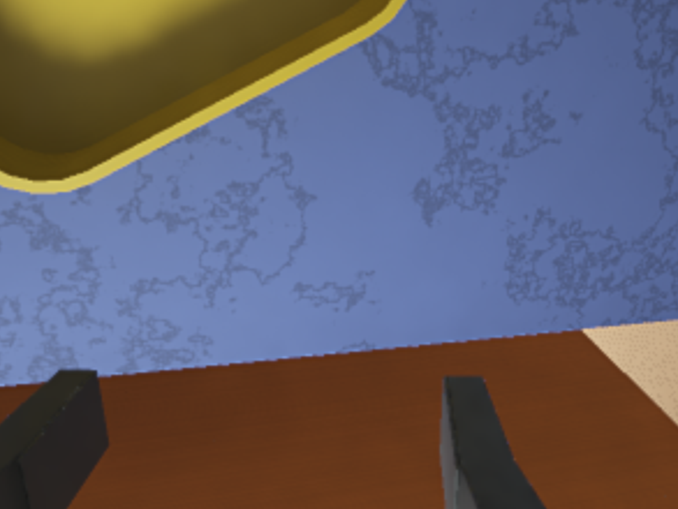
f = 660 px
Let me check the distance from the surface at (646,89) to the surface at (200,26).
Around 26.9 centimetres, point to point.
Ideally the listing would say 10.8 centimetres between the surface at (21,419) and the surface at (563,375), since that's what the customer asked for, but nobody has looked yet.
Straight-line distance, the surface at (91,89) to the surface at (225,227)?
~9.8 centimetres
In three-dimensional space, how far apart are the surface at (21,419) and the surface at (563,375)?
Around 82.1 centimetres, point to point.
